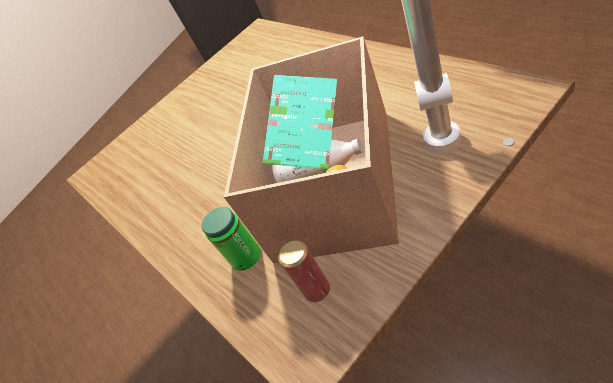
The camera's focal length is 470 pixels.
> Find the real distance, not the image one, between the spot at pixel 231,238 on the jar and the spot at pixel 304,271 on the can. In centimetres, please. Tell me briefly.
Straight line: 18.3 centimetres.
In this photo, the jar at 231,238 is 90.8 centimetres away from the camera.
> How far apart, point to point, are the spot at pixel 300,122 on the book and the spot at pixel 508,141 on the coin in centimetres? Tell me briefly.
42.4 centimetres
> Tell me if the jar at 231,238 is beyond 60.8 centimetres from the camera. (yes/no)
Yes
